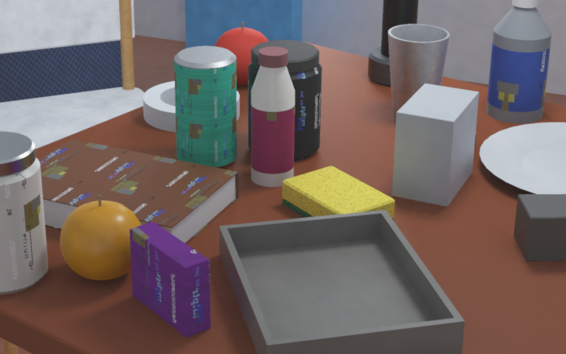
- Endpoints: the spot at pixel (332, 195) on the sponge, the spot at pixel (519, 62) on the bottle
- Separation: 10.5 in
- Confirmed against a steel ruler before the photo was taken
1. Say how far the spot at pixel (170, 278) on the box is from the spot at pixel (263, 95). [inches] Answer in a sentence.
I get 8.7 in.
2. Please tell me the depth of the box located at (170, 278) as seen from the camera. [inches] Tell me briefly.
27.9 in.
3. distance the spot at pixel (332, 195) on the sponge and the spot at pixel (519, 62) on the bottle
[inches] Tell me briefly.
Using the given value, 10.5 in.
